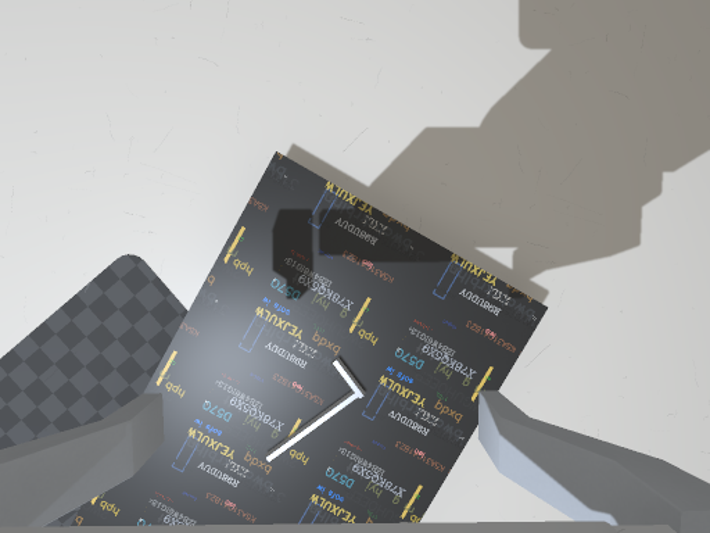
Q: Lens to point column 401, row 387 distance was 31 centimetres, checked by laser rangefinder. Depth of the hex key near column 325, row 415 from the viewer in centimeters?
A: 30.5 centimetres
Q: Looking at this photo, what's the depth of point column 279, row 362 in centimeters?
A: 30.8 centimetres
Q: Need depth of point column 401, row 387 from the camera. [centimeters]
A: 31 centimetres
